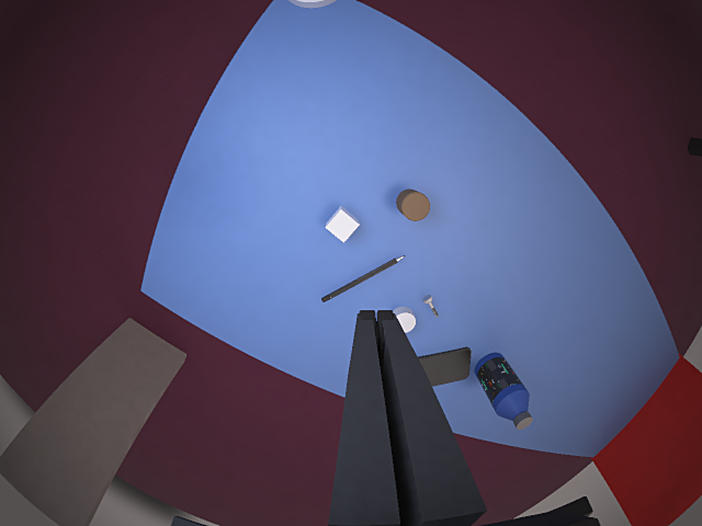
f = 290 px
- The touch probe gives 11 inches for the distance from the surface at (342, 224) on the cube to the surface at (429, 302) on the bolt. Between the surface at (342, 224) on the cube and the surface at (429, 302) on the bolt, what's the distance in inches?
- 11 inches
